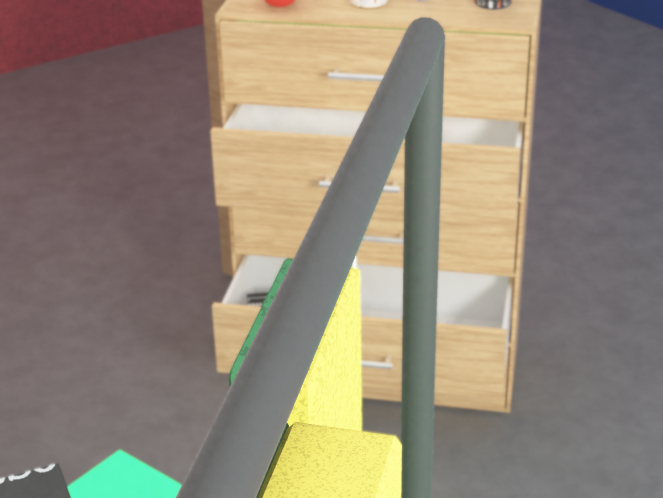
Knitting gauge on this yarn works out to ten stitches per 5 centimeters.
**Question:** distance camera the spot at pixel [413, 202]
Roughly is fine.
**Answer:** 59 centimeters

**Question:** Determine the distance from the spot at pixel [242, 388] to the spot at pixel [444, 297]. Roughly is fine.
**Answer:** 215 centimeters

